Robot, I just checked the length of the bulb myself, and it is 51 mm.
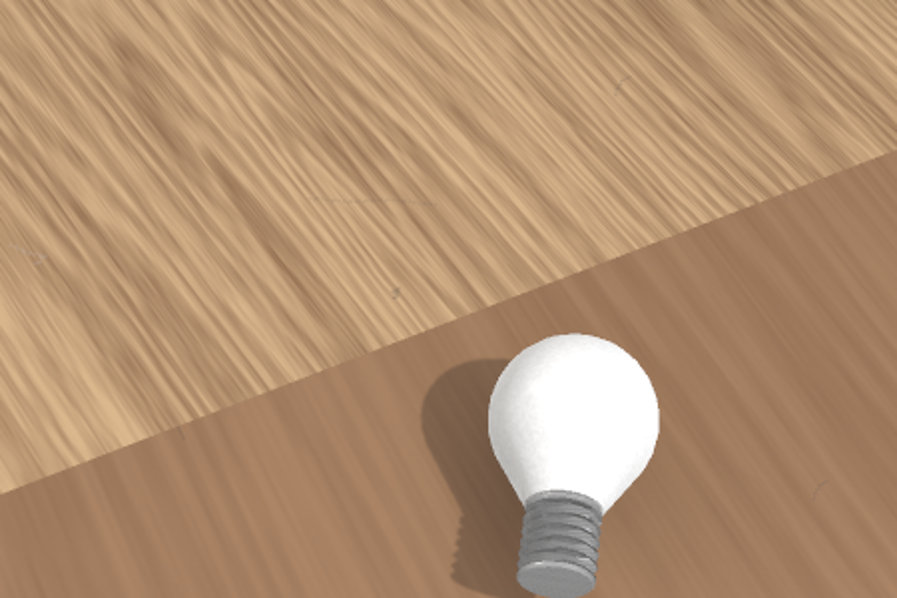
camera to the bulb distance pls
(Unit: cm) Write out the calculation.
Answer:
True size ~ 5.1 cm (from the question)
Edge pixels: (574, 335), (574, 597)
Size in the image = 597 - 335 = 262 px
Focal length ~ 1350 px
Distance from the camera = focal length * true size / size in the image = 1350 * 5.1 / 262 = 26.3 cm
